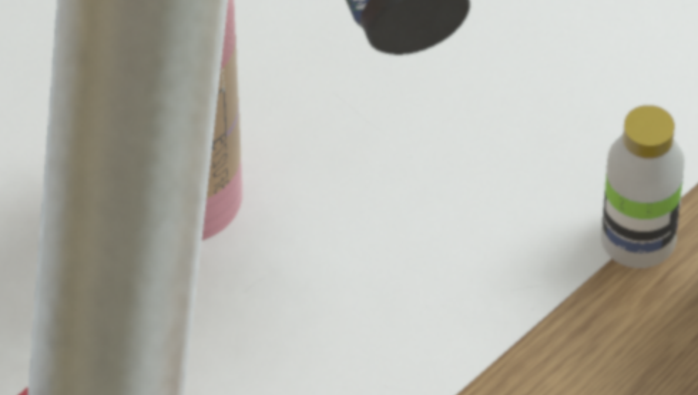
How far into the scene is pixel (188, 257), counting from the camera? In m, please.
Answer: 1.85
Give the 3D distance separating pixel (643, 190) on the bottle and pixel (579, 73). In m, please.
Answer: 0.17
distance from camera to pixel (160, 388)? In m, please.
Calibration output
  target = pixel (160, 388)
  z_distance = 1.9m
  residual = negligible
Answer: 1.9
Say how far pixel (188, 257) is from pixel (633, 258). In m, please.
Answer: 0.48
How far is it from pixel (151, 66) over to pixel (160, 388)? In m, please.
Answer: 0.21
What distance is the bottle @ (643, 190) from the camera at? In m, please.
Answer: 2.2
